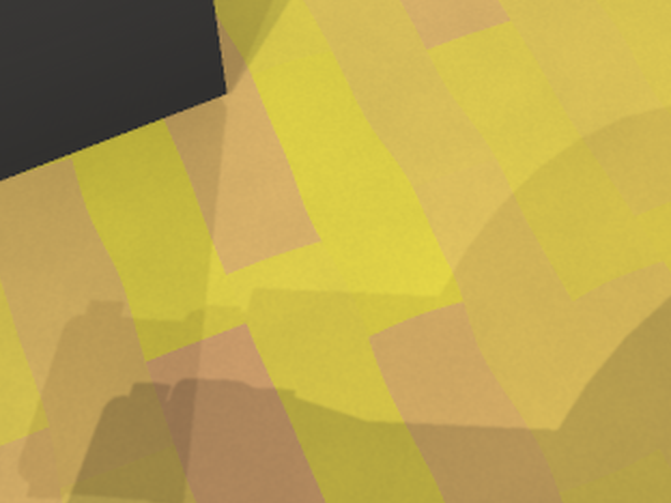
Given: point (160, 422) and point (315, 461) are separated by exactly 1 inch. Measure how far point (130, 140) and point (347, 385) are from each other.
around 2.4 inches

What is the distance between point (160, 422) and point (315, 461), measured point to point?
1 inch

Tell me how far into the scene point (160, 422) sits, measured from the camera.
around 6.7 inches

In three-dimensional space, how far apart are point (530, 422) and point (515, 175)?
around 1.8 inches

